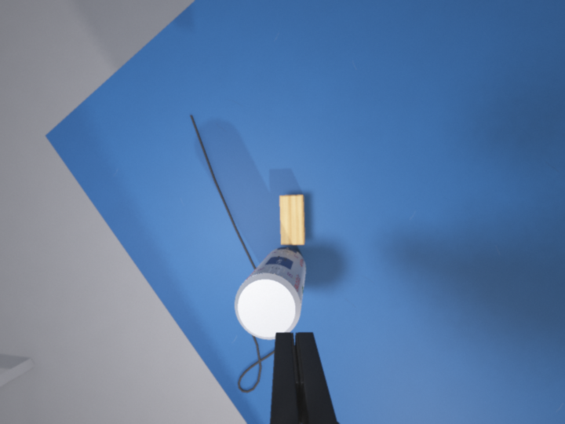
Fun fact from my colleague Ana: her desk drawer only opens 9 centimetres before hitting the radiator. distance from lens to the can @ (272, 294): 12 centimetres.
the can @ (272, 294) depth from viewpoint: 12 centimetres
